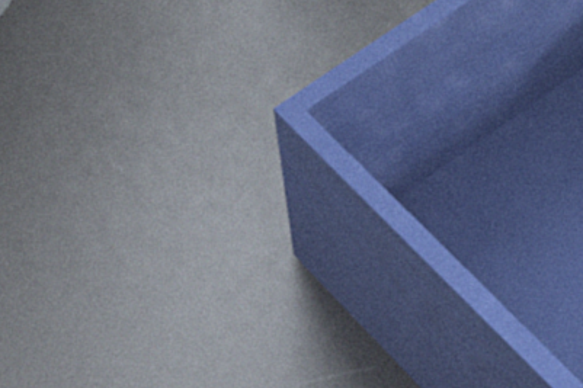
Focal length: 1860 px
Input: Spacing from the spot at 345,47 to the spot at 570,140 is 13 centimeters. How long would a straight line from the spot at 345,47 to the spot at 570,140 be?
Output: The answer is 13 centimeters.
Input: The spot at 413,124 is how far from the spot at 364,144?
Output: 3.1 centimeters
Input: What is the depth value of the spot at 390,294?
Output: 81.4 centimeters.
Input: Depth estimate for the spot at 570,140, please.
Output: That's 92.1 centimeters.
